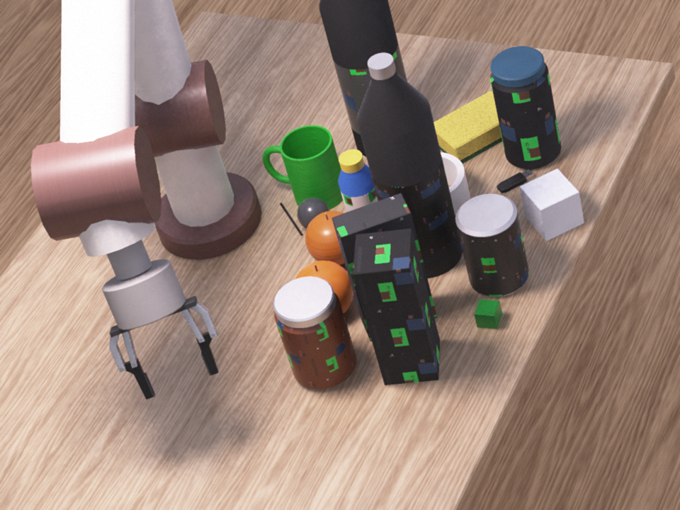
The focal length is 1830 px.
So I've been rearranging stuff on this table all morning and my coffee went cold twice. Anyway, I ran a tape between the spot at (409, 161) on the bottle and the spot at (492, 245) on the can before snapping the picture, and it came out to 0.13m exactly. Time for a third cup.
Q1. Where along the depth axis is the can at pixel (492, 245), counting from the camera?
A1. 1.99m from the camera.

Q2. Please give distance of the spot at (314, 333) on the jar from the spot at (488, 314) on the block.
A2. 0.2m

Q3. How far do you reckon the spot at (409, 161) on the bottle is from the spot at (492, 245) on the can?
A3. Based on your figure, 0.13m.

